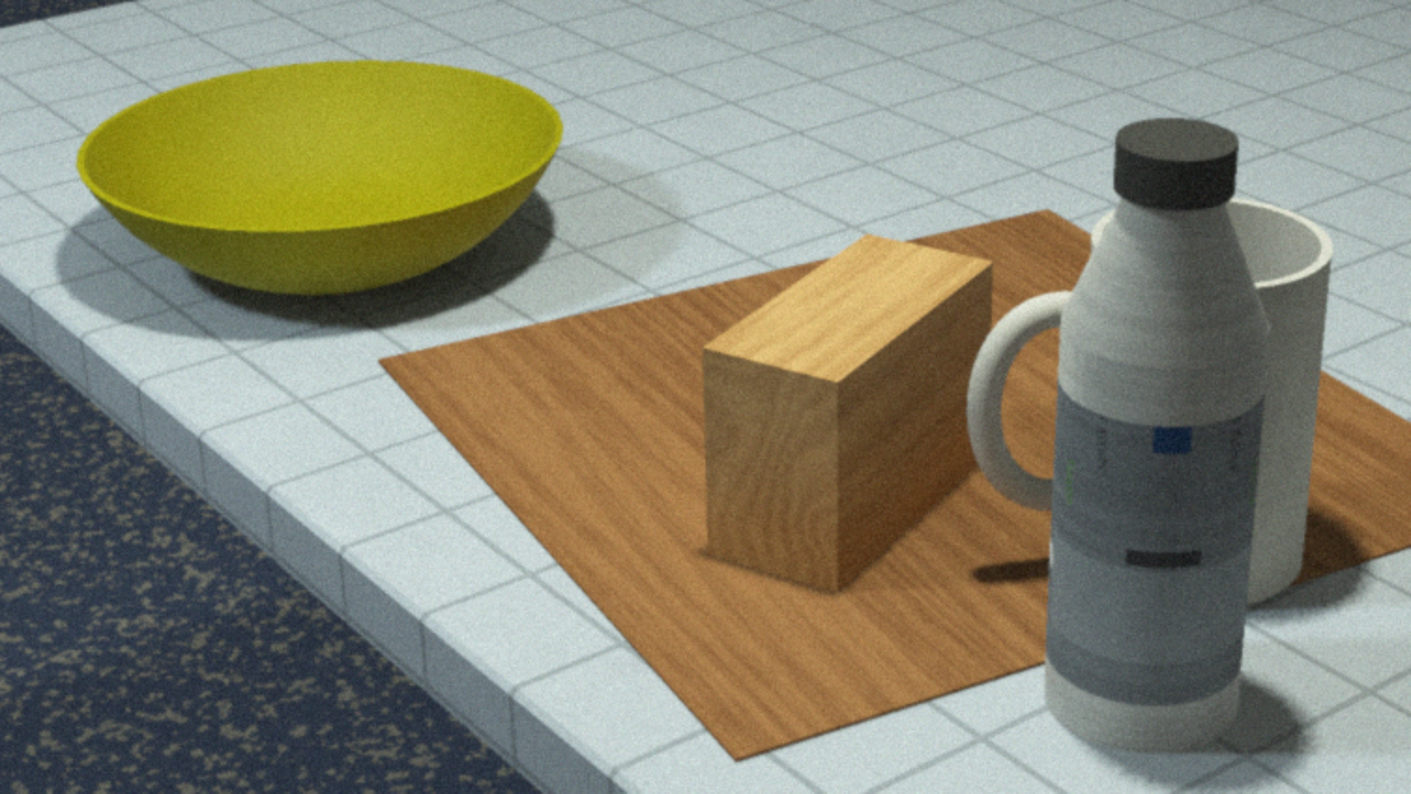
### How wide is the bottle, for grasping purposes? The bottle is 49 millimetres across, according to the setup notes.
49 millimetres

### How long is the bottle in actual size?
161 millimetres

